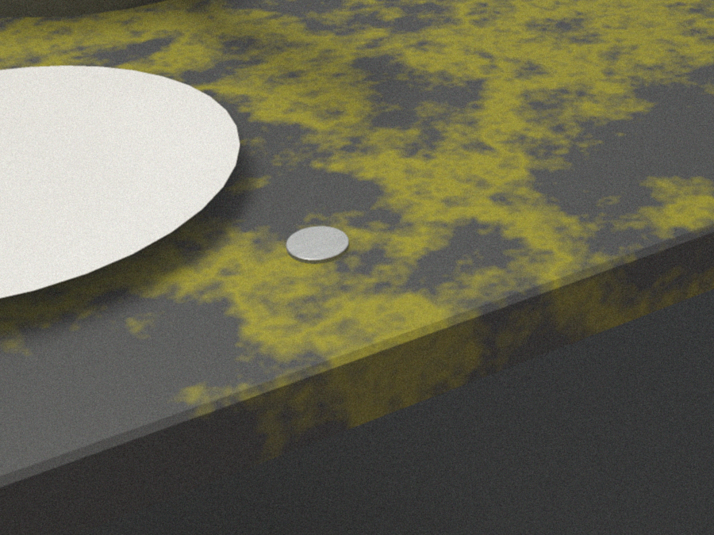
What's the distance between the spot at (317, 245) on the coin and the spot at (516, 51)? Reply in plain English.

Between the spot at (317, 245) on the coin and the spot at (516, 51), the distance is 20 centimetres.

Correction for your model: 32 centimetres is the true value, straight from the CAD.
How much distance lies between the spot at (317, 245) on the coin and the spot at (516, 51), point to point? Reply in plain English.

The spot at (317, 245) on the coin and the spot at (516, 51) are 32 centimetres apart.

